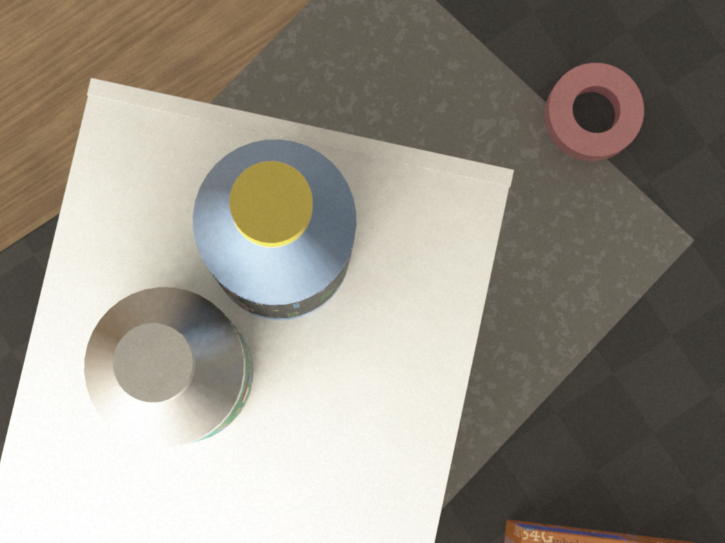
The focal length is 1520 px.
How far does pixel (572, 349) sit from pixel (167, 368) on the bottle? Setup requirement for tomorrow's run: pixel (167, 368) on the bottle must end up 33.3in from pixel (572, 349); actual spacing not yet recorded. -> Just about 19.5in.
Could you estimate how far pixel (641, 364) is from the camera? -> Roughly 39.9in from the viewpoint.
